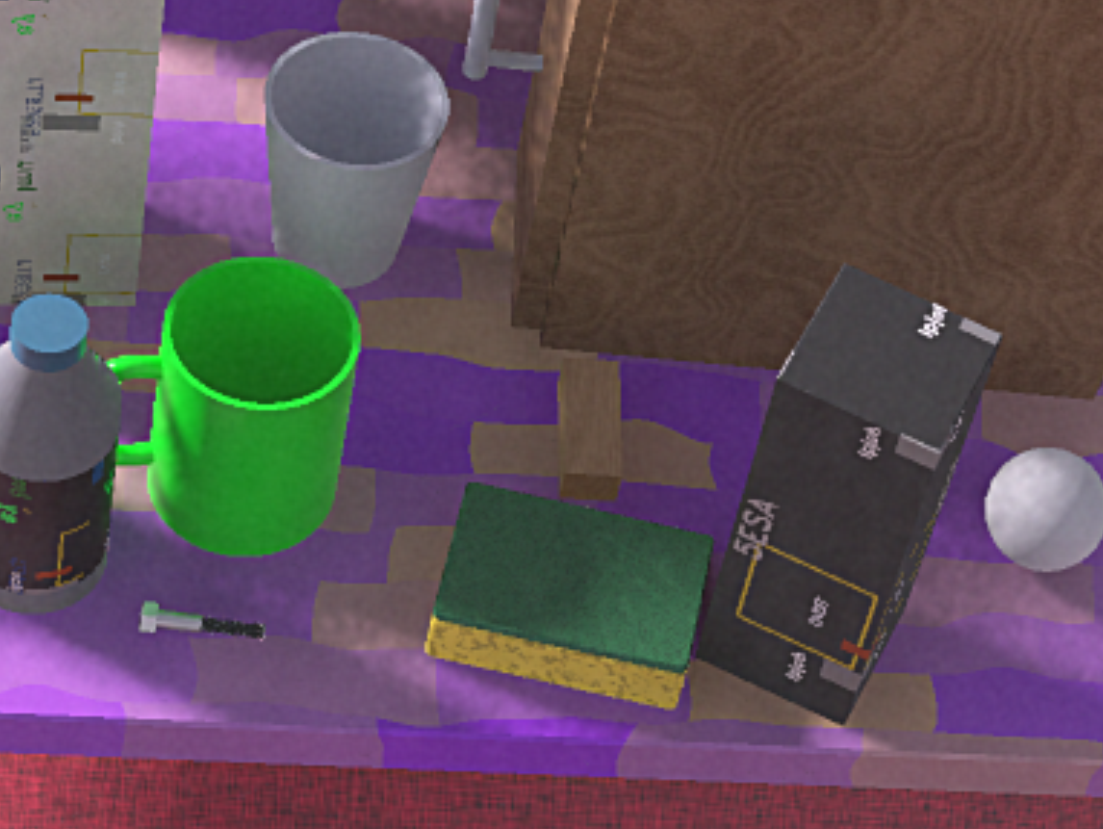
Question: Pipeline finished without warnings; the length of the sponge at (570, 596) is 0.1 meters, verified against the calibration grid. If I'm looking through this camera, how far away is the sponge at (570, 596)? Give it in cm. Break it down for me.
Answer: Actual size ≈ 10.0 cm (as stated)
Edges: (445, 567), (696, 623)
Size in pixels = sqrt((696 - 445)^2 + (623 - 567)^2) = 257 px
Focal length ≈ 3930 px
Distance from the camera = focal length * actual size / size in pixels = 3930 * 10.0 / 257 = 152.9 cm
